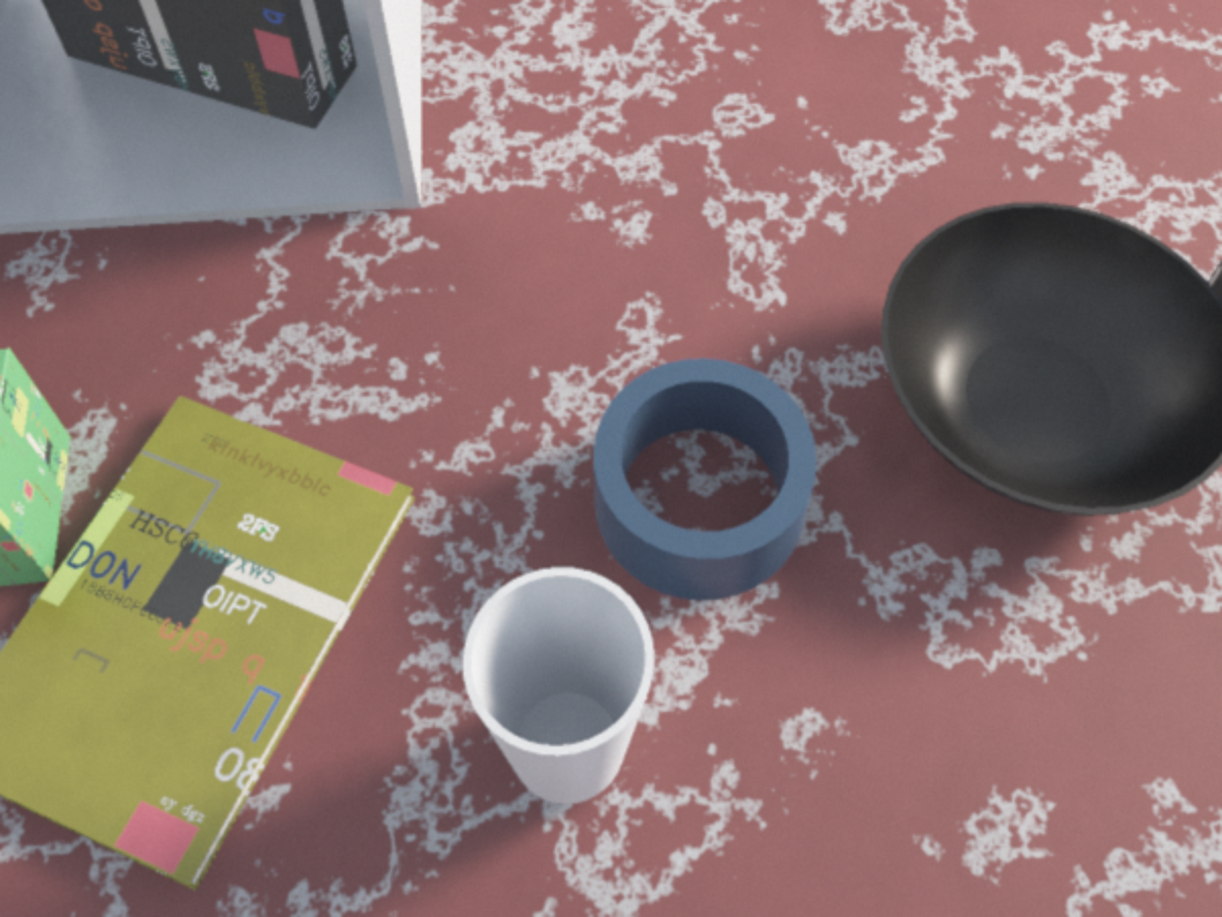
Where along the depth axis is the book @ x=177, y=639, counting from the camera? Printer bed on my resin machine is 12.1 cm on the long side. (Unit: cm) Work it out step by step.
True span ≈ 18.7 cm
Opposite edges: (60, 824), (277, 436)
Span in the image = √((277 − 60)² + (824 − 436)²) = 445 px
Focal length ≈ 1370 px
Depth = focal length × true span / span in the image = 1370 × 18.7 / 445 = 57.6 cm
